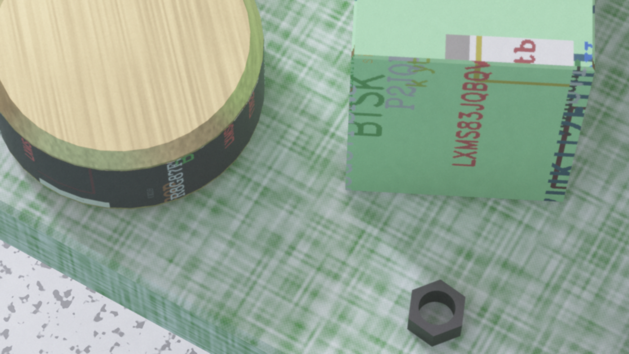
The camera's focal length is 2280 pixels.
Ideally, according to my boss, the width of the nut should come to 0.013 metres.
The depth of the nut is 0.678 metres.
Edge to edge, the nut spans 0.016 metres.
